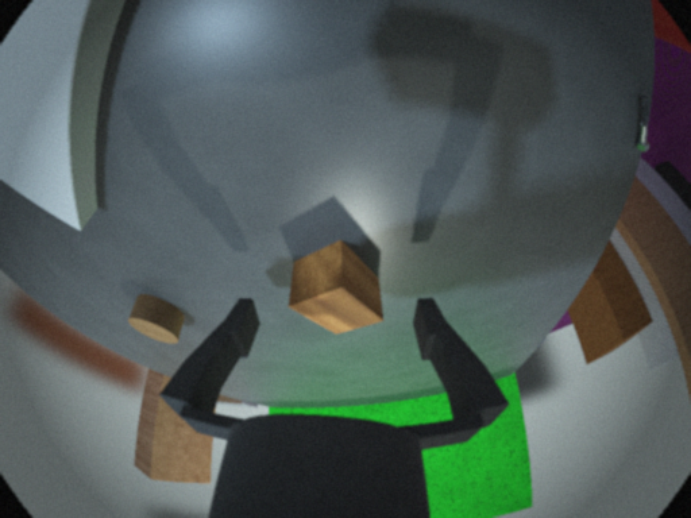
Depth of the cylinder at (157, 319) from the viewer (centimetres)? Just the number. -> 18
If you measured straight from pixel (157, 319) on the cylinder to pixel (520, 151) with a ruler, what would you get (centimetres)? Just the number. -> 28.8
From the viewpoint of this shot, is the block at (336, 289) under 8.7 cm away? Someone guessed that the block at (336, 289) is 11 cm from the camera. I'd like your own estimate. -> no
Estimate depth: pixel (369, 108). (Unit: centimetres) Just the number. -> 8.3
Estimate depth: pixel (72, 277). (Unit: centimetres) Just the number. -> 16.7
